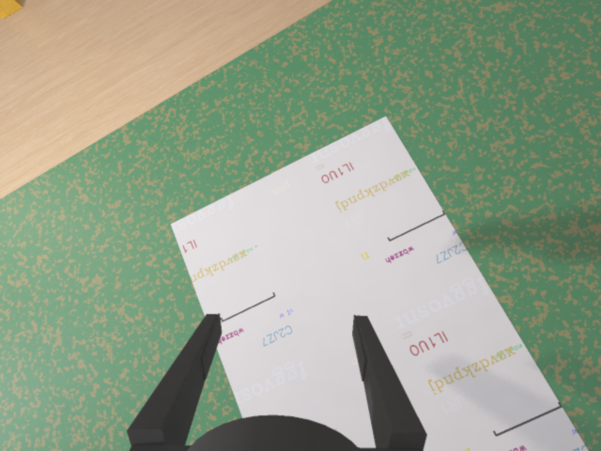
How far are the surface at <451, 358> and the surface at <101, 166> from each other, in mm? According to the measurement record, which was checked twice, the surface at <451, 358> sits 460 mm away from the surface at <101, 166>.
From the surface at <451, 358> to the surface at <101, 166> it is 460 mm.
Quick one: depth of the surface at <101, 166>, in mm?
The range from the camera to the surface at <101, 166> is 394 mm.
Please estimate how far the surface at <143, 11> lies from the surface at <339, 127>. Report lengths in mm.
The distance from the surface at <143, 11> to the surface at <339, 127> is 2356 mm.
